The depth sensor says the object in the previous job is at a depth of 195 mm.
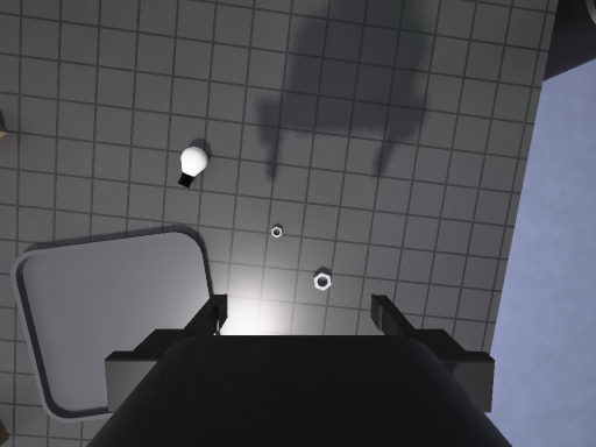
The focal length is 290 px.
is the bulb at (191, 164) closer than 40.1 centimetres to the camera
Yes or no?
Yes
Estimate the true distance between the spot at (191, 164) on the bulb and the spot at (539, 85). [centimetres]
34.1 centimetres
